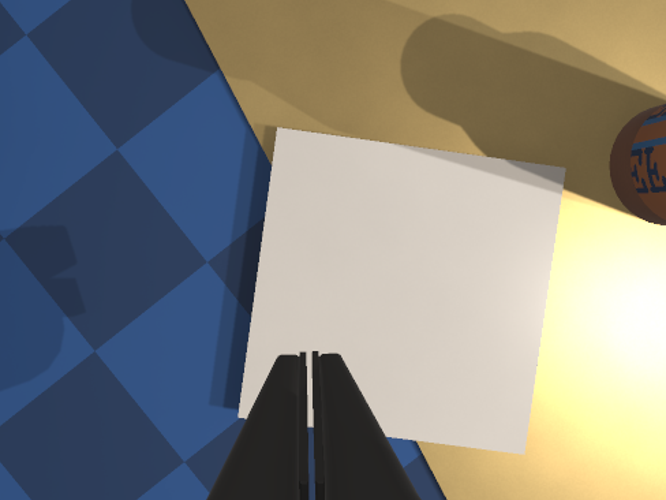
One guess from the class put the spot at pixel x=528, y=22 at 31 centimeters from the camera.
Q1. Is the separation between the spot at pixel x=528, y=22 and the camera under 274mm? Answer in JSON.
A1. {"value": true}

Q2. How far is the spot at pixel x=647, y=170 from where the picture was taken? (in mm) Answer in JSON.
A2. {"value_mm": 216}

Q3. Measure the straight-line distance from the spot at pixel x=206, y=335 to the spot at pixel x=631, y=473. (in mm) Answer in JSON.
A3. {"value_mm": 158}

